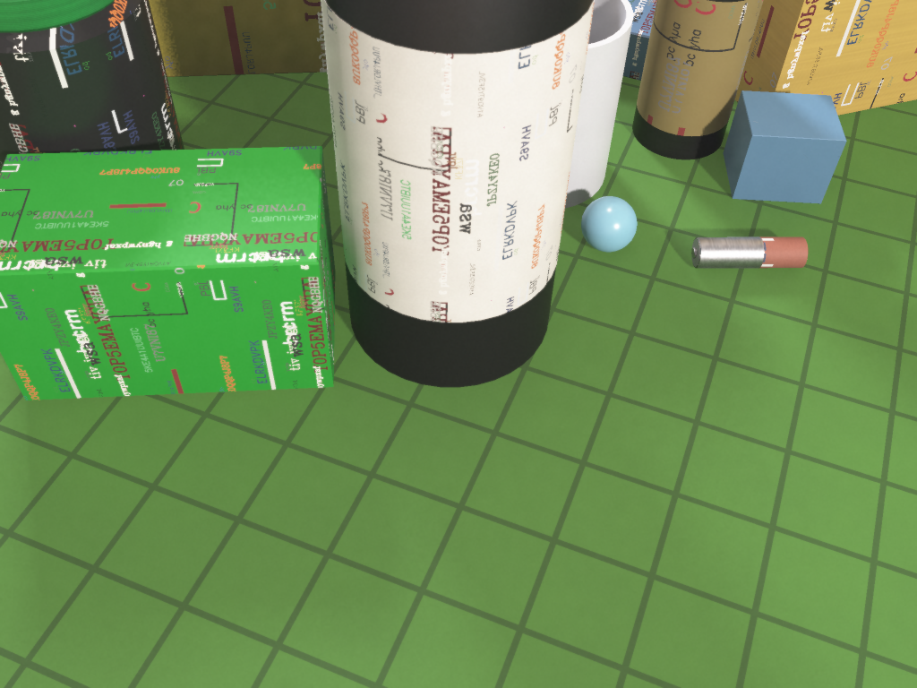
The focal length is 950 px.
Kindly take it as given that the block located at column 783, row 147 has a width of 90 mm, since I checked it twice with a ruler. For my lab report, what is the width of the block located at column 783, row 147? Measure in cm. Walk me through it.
Real size = 9.0 cm (as stated)
So the width is 9.0 cm.
